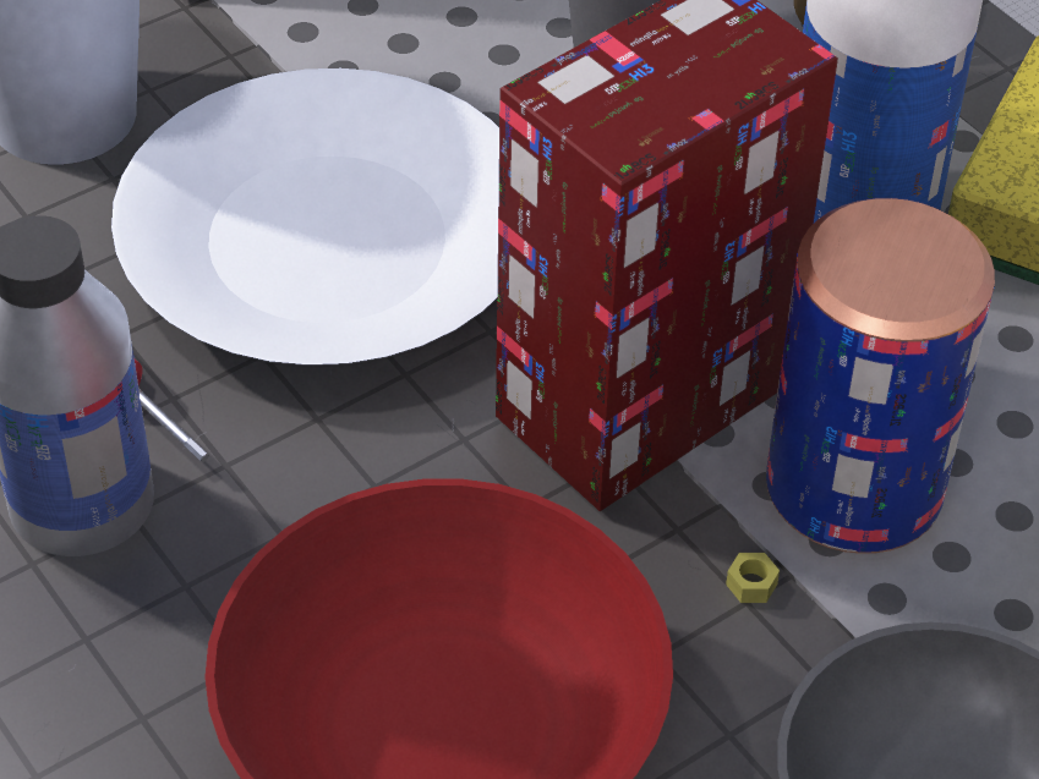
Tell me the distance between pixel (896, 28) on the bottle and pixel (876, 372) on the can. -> 14 cm.
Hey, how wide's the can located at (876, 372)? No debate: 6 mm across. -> That 6 mm doesn't fit this picture. I'd estimate 6 cm.
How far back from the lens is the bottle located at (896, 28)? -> 85 cm.
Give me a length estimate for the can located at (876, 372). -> 13 cm.
